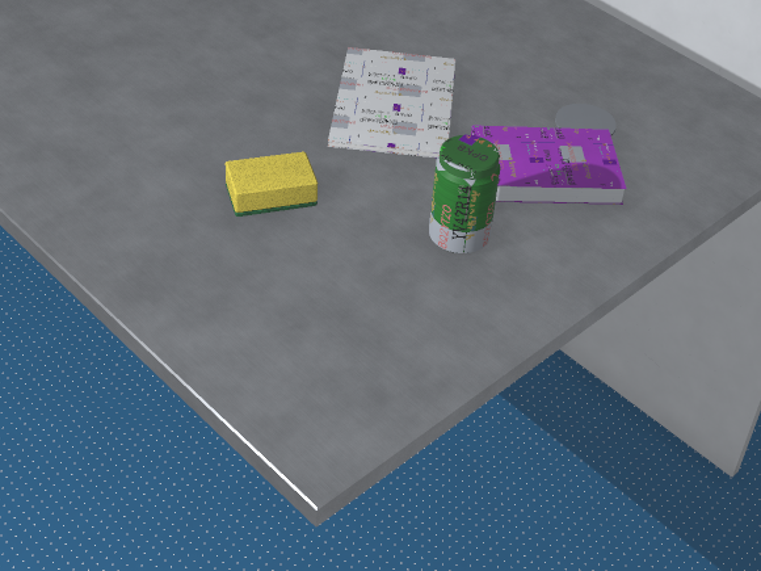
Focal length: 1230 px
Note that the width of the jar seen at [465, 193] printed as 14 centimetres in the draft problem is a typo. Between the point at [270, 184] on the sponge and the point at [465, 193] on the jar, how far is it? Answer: 24 centimetres
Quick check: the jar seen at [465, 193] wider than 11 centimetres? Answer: No
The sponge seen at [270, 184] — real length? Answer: 10 centimetres
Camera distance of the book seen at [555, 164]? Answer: 159 centimetres
